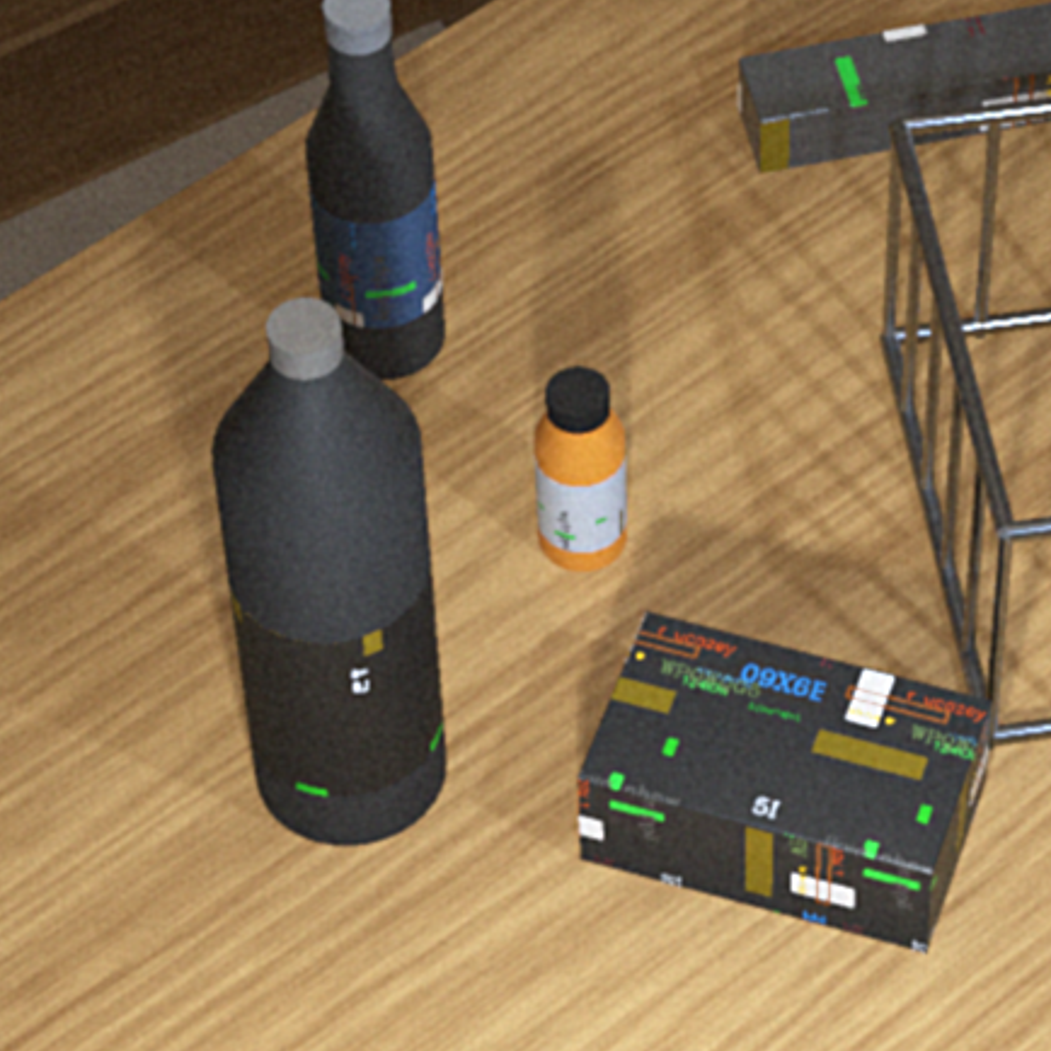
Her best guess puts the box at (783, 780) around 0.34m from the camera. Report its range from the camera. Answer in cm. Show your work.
Real size ≈ 11.6 cm
Edge pixels: (747, 905), (815, 655)
Size in the image = sqrt((815 - 747)^2 + (905 - 655)^2) = 259 px
Focal length ≈ 4490 px
Distance = focal length * real size / size in the image = 4490 * 11.6 / 259 = 201.1 cm
